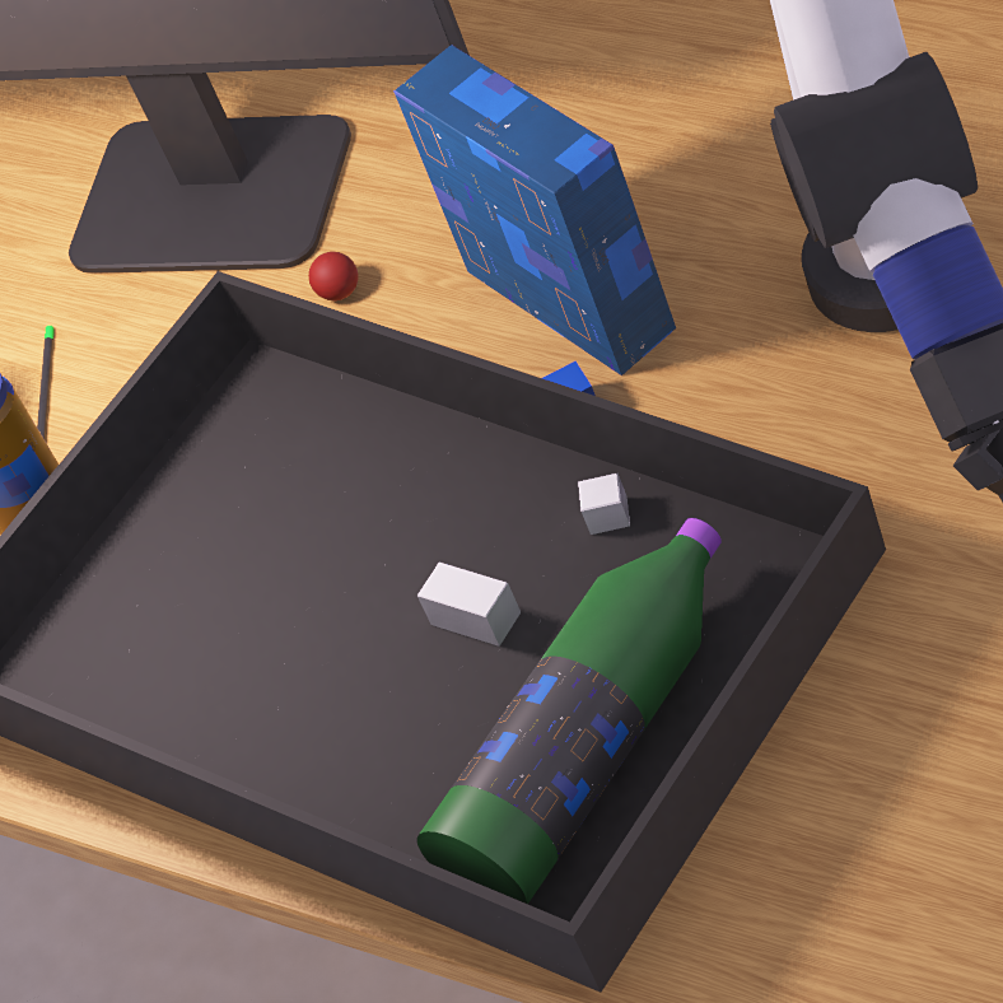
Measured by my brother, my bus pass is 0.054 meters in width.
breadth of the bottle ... 0.09 meters
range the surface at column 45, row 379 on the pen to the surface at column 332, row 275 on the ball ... 0.25 meters
